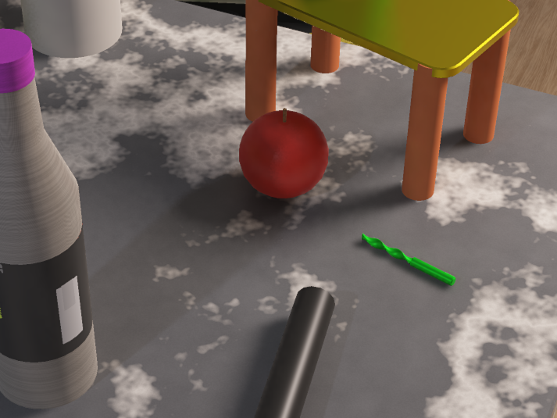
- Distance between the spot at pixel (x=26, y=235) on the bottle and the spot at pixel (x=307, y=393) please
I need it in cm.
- Approx. 19.1cm.
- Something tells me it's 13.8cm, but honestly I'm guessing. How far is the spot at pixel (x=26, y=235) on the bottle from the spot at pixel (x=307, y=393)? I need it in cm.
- Approx. 19.1cm.
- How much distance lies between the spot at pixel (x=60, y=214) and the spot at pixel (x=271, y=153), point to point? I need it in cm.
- Approx. 22.1cm.
